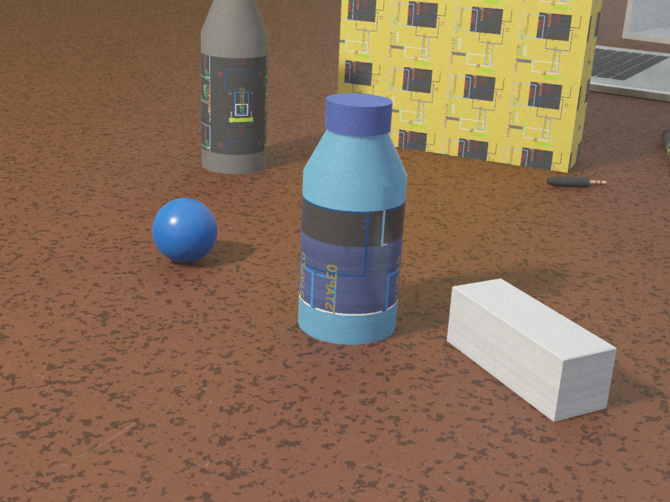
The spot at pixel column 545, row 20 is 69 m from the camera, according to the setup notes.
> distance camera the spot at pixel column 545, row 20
That 69 m doesn't fit this picture. I'd estimate 69 cm.
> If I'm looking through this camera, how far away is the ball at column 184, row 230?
48 cm
